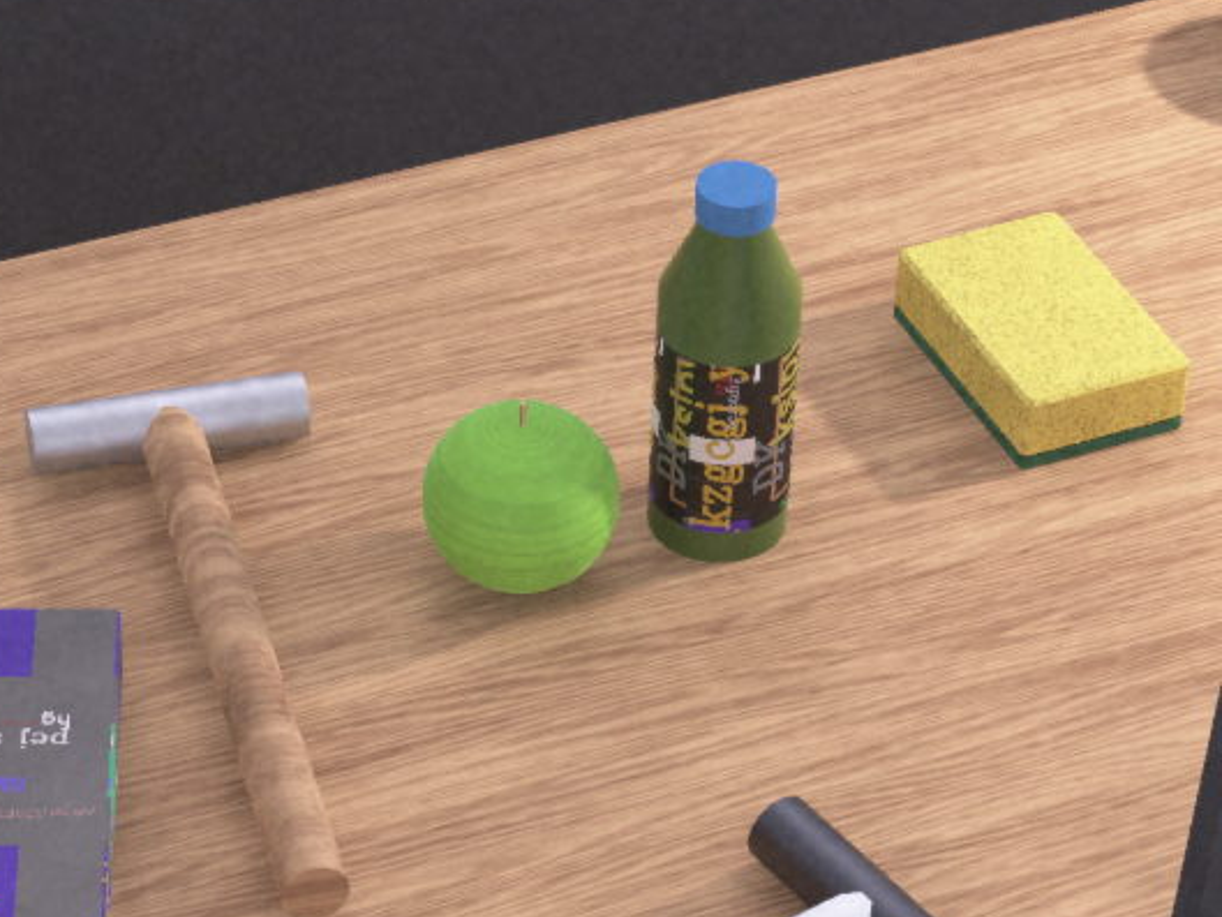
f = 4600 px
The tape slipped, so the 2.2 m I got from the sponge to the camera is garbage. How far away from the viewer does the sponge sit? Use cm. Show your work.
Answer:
True size ≈ 8.1 cm
Opposite edges: (966, 400), (1113, 277)
Size in pixels = √((1113 - 966)² + (400 - 277)²) = 192 px
Depth = focal length · true size / size in pixels = 4600 · 8.1 / 192 = 194.1 cm
